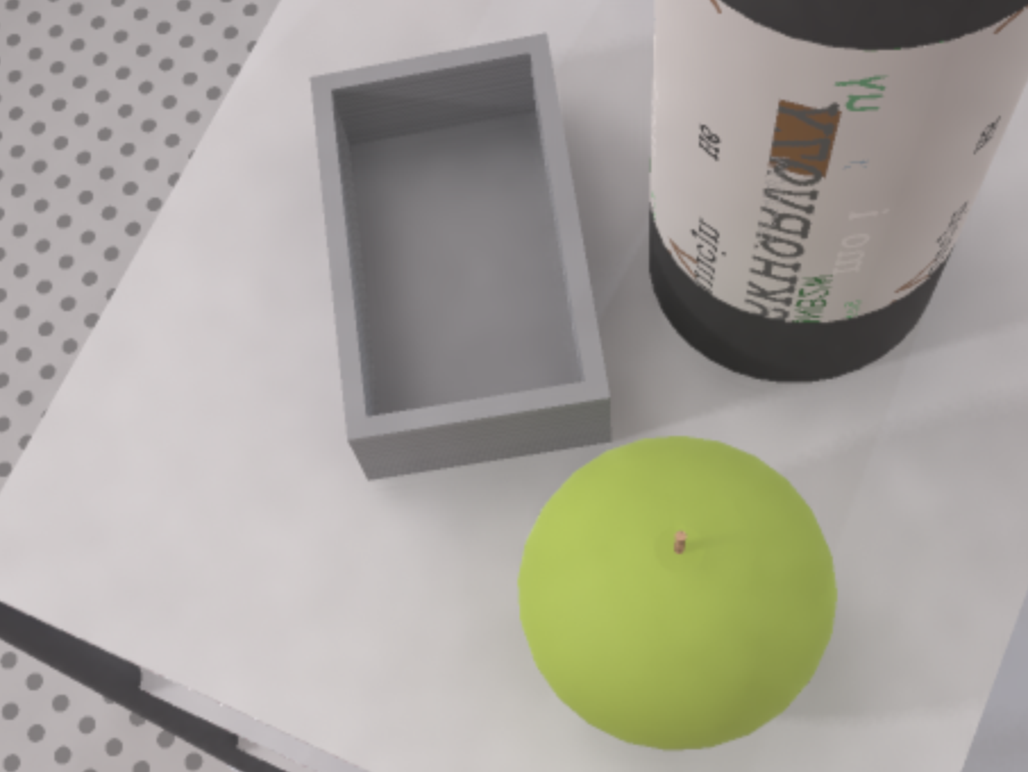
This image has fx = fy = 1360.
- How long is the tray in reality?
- Around 129 mm
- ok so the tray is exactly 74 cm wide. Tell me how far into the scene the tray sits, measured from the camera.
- Around 435 mm
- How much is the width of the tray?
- That 74 cm doesn't fit this picture. I'd estimate 74 mm.
